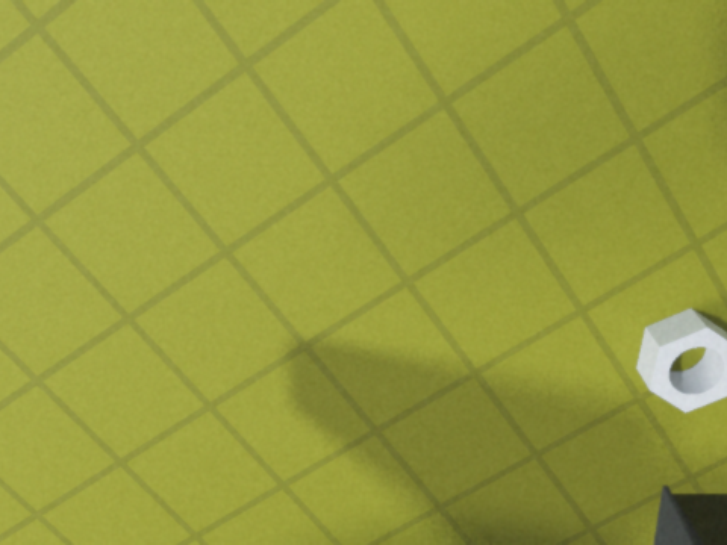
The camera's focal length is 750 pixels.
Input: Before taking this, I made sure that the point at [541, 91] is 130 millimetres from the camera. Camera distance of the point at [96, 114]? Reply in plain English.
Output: The depth is 134 millimetres.
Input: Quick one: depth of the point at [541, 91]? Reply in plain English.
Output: 130 millimetres from the camera.
